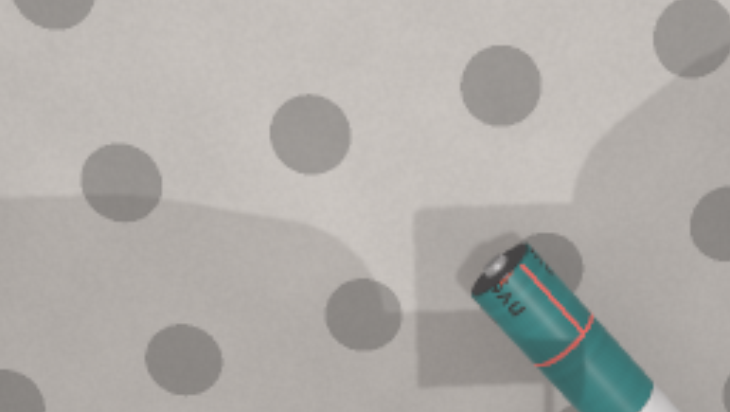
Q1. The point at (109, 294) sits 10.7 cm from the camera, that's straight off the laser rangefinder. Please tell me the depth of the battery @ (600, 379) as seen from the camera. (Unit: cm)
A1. 9.6 cm

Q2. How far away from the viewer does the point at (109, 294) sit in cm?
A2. 10.7 cm

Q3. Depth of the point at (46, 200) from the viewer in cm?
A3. 10.5 cm

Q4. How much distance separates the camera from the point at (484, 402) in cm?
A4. 10.7 cm

